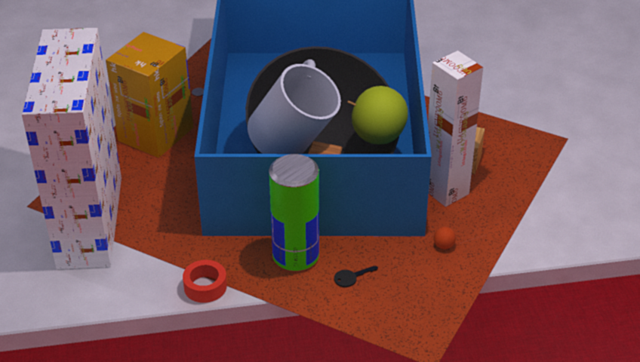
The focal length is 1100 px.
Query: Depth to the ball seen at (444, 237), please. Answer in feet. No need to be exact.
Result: 4 ft
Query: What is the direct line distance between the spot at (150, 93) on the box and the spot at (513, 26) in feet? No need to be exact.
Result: 2 ft
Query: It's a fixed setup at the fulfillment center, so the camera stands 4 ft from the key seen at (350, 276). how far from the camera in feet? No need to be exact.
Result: 4 ft
